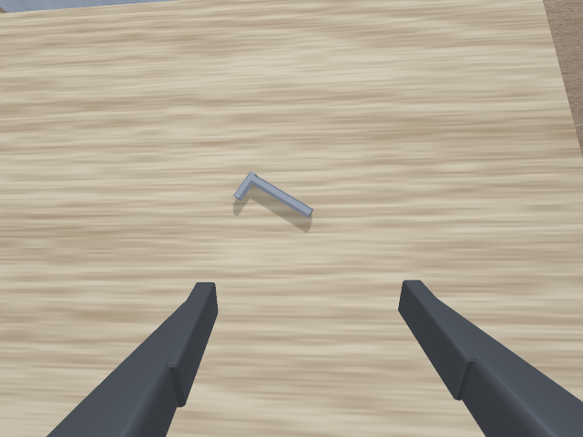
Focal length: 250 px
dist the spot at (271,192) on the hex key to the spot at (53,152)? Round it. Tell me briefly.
Looks like 7 inches.
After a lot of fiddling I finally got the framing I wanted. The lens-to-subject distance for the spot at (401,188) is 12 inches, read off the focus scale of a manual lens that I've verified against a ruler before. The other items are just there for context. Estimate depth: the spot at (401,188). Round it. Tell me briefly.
That's given as 12 inches.
